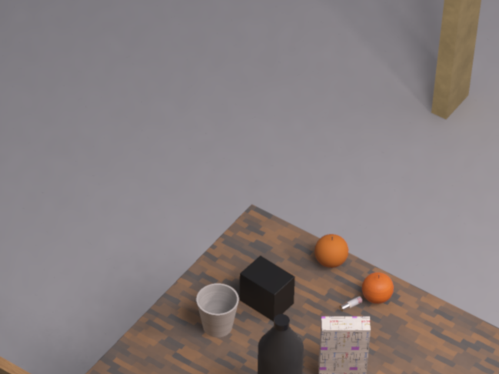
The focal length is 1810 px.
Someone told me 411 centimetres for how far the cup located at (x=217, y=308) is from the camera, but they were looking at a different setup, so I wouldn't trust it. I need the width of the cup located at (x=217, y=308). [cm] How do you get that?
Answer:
Depth ≈ 372.3 cm
Opposite edges: (199, 310), (235, 310)
Size in pixels = 235 − 199 = 36 px
True size = depth × size in pixels ÷ focal length = 372.3 × 36 ÷ 1810 = 7.4 cm
